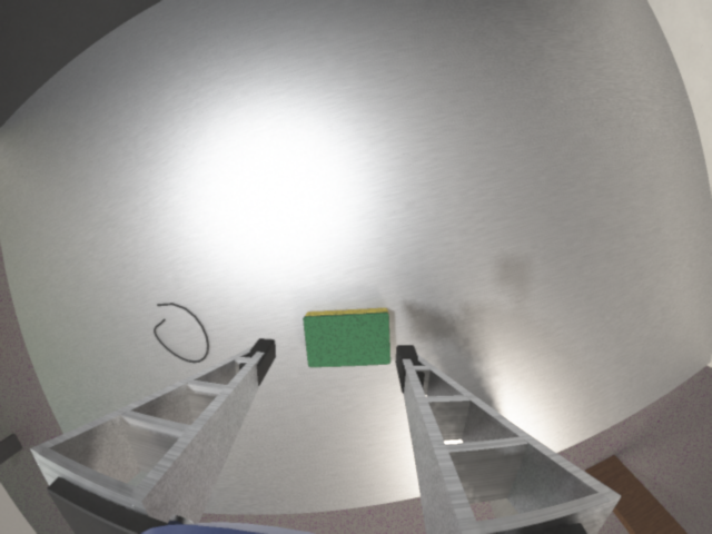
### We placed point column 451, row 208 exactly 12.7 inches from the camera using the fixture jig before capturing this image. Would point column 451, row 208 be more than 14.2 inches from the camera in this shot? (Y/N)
N.

